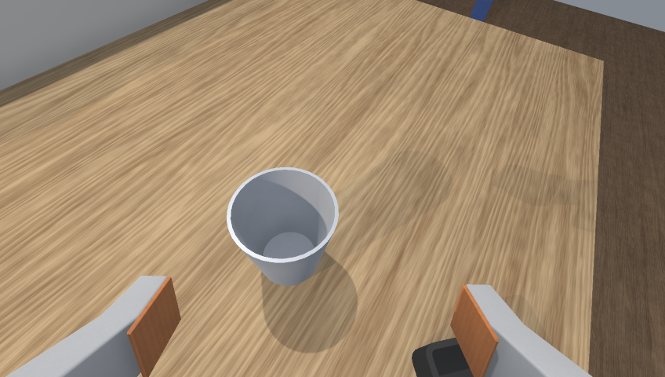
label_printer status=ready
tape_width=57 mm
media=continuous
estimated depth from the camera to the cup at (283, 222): 310 mm
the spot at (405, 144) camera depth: 425 mm
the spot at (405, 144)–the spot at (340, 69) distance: 206 mm
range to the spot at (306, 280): 297 mm
